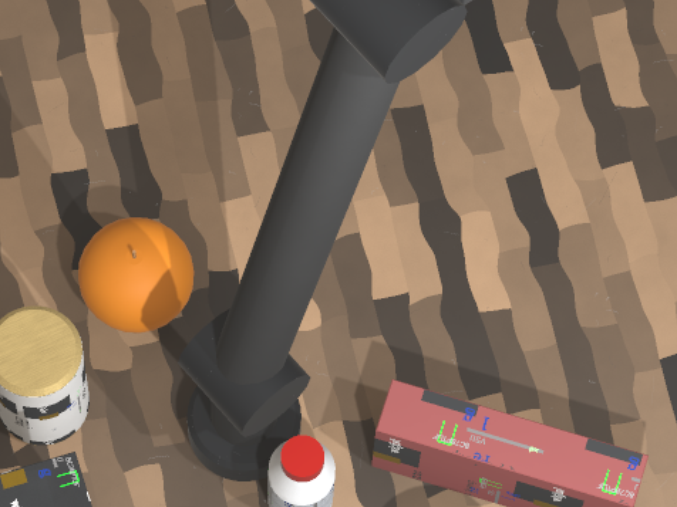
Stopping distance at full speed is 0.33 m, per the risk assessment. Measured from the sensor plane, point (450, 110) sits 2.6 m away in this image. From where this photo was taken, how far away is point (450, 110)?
You said it's 2.6 m.
